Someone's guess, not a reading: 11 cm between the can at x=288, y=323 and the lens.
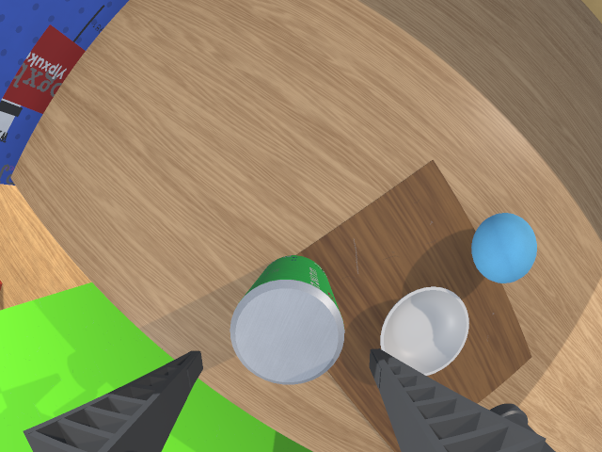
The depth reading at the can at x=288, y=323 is 16 cm.
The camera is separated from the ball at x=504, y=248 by 22 cm.
